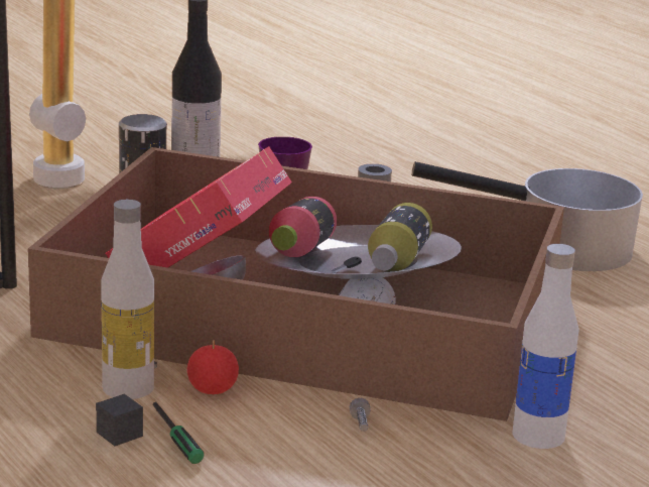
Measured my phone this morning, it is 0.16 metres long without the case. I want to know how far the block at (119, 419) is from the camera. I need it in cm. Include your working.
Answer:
True span ≈ 5.3 cm
Edge pixels: (97, 427), (142, 412)
Span in the image = √((142 − 97)² + (427 − 412)²) = 47 px
Focal length ≈ 1520 px
Distance from the camera = focal length × true span ÷ span in the image = 1520 × 5.3 ÷ 47 = 171.4 cm
